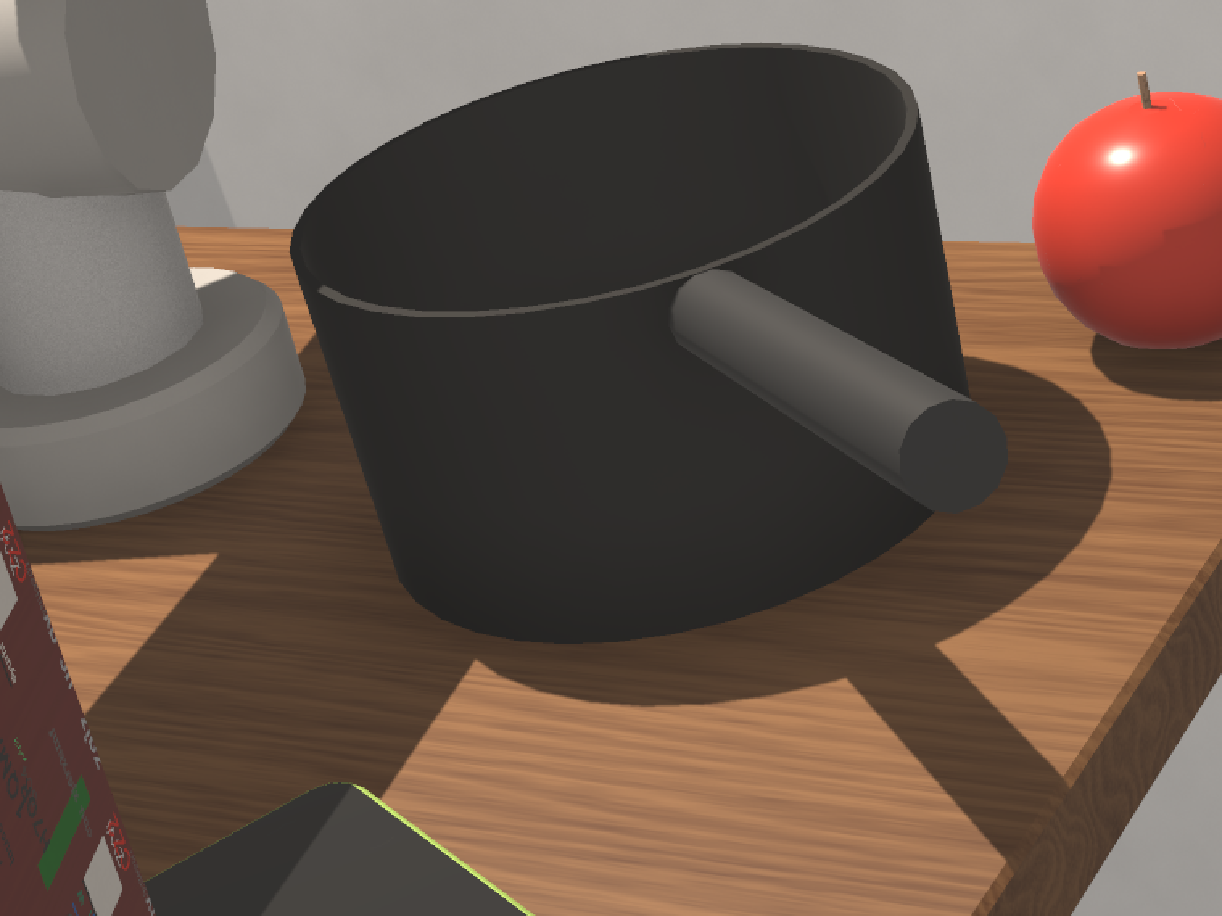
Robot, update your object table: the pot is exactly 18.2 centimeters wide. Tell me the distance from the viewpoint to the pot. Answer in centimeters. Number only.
82.4
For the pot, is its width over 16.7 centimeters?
yep
